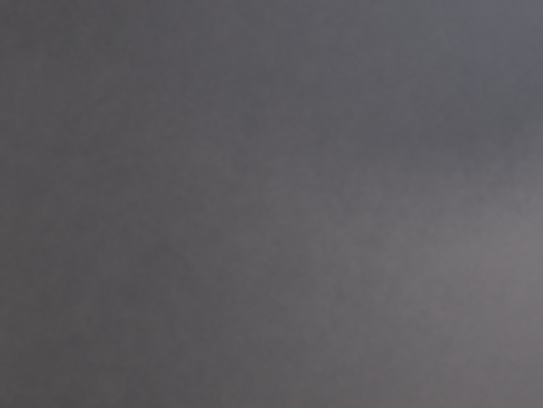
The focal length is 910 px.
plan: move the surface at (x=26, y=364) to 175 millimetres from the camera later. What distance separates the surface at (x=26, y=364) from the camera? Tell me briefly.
218 millimetres from the camera.
